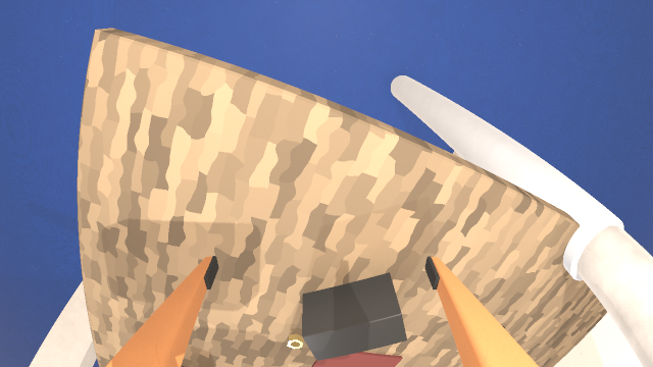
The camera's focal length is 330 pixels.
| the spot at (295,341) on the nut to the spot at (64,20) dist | 143 centimeters |
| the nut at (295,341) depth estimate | 32.3 centimeters |
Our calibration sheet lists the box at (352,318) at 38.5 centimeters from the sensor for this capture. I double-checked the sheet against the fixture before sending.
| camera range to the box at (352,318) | 38.5 centimeters |
